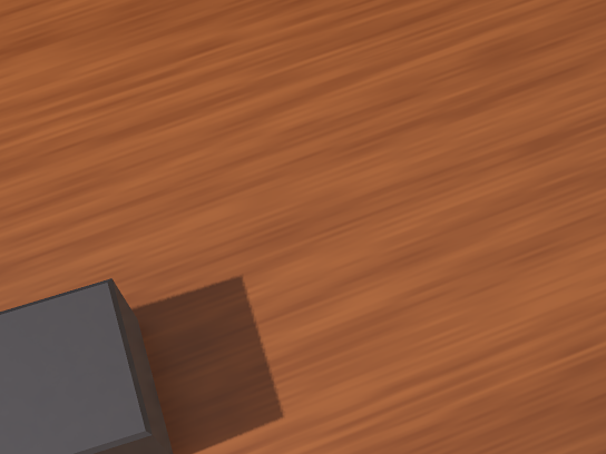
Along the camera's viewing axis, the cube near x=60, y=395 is 28.3 cm out.
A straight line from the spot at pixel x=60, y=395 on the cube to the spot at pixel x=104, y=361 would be 1.3 cm long.
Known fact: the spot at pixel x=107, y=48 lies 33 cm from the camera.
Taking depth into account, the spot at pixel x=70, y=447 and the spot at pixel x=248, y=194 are 8.7 cm apart.
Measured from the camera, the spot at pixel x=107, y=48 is 33 cm away.
